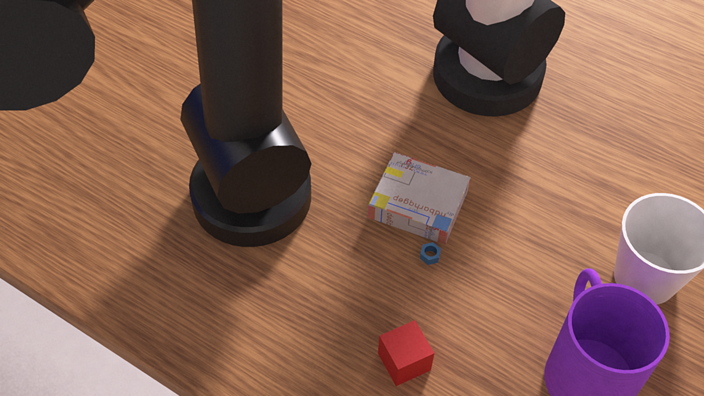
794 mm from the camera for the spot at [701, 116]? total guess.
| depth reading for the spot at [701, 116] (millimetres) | 1055 |
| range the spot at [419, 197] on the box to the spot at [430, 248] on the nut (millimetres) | 54 |
